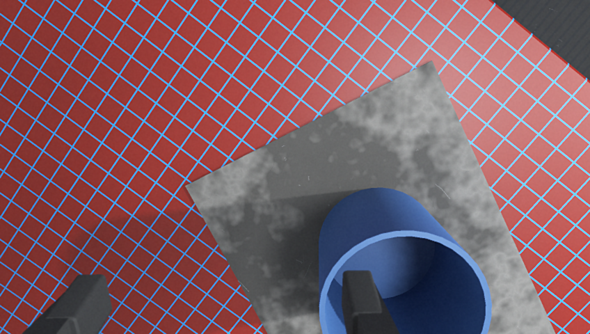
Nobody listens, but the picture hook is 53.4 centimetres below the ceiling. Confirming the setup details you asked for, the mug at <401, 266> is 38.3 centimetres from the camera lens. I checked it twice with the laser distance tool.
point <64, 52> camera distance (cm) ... 37.3
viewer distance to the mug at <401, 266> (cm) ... 38.3
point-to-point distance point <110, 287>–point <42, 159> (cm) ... 13.8
